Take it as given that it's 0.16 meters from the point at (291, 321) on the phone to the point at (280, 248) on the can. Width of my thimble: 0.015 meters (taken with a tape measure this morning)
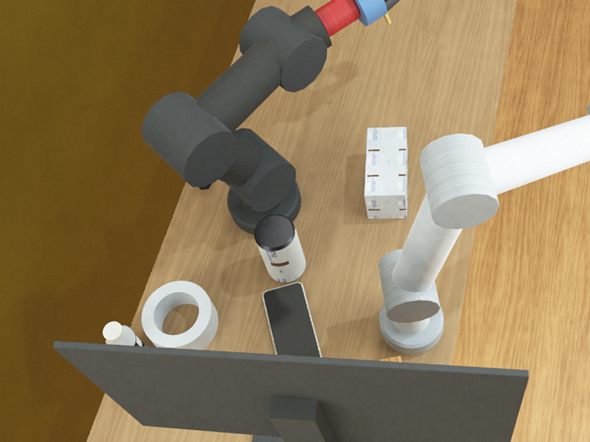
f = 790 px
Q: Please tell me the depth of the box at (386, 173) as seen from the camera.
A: The box at (386, 173) is at a depth of 1.57 meters.
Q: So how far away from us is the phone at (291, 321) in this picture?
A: The distance between the lens and the phone at (291, 321) is 1.53 meters.
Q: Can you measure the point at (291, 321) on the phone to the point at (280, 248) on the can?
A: Between the point at (291, 321) on the phone and the point at (280, 248) on the can, the distance is 0.16 meters.
